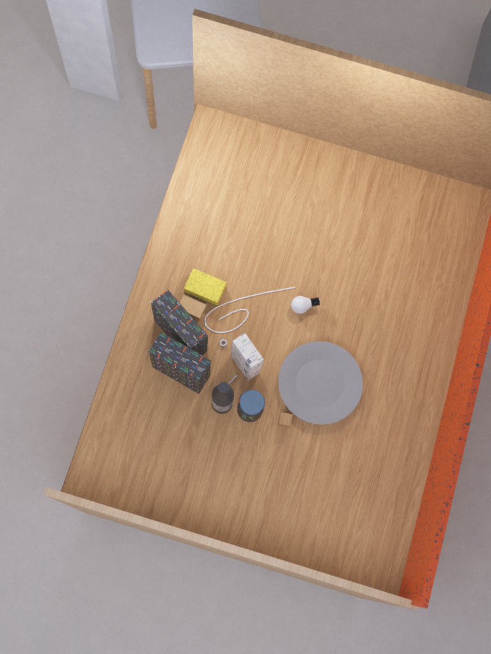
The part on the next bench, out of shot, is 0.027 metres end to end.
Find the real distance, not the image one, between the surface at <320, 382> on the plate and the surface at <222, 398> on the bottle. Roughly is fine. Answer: 0.3 metres.
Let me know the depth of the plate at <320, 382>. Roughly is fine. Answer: 2.5 metres.
